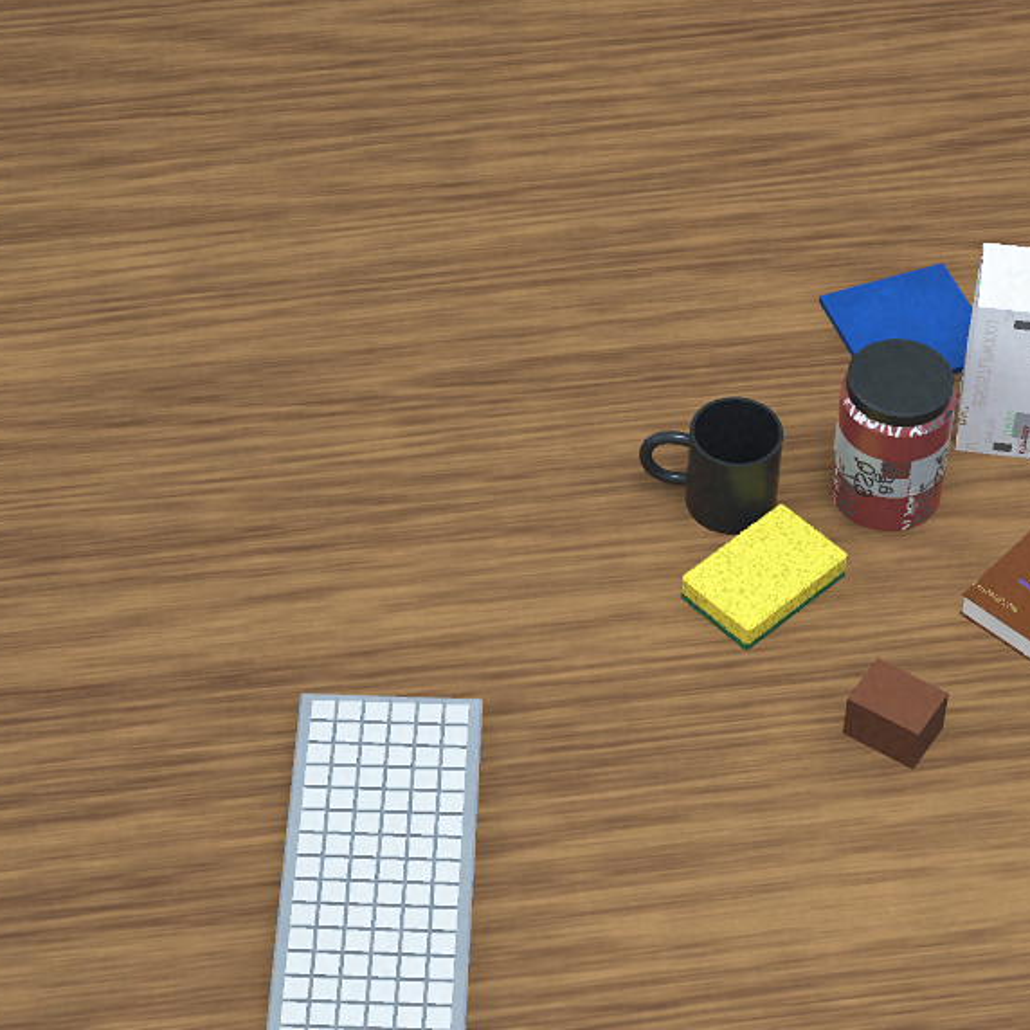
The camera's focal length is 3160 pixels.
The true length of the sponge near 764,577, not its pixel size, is 11 cm.
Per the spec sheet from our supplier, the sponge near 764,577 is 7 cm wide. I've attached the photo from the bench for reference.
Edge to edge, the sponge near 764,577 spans 7 cm.
